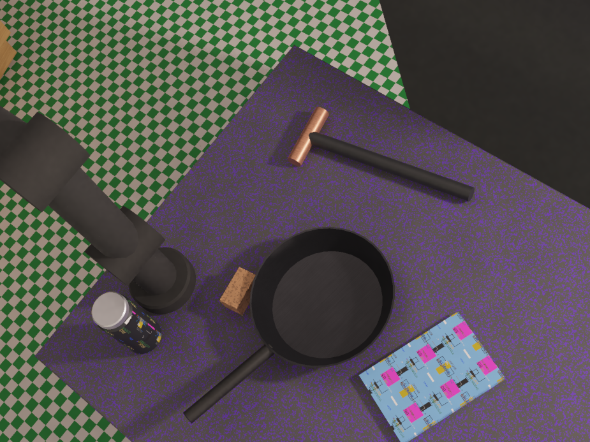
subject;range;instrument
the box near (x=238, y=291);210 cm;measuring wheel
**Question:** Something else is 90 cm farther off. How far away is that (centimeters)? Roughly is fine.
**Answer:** 300 cm.

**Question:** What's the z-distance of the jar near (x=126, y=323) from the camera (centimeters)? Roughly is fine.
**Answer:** Roughly 199 cm.

